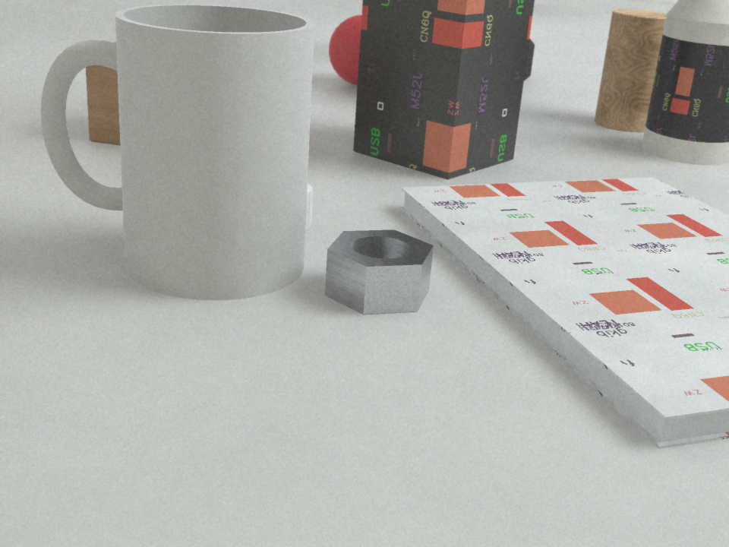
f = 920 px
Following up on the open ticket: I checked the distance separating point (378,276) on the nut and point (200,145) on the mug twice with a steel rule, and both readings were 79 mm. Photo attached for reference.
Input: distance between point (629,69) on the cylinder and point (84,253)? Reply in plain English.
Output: 410 mm
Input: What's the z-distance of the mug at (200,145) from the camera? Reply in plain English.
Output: The depth is 321 mm.
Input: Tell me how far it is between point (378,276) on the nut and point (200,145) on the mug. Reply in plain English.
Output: Straight line: 79 mm.
